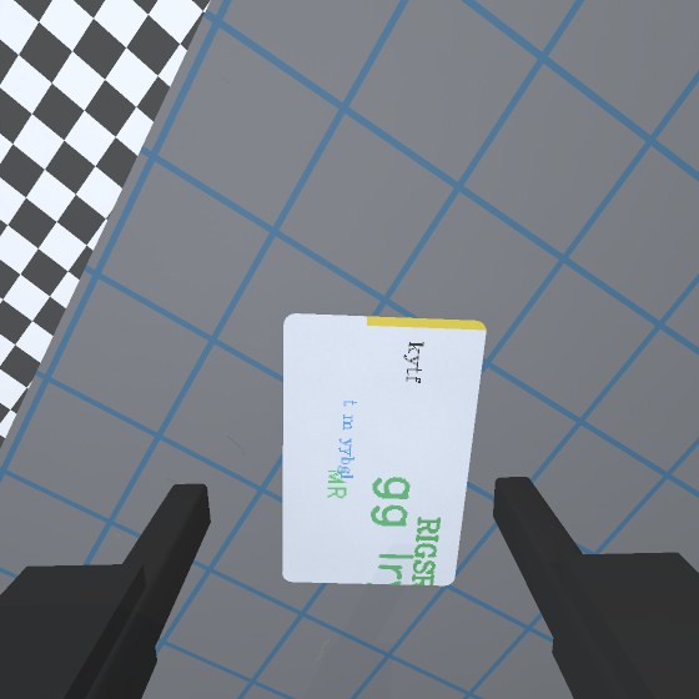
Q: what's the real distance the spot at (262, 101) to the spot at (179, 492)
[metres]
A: ~0.09 metres
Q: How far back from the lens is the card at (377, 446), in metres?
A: ~0.14 metres
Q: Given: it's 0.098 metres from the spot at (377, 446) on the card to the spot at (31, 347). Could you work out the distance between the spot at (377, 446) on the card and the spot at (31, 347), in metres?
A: 0.098 metres
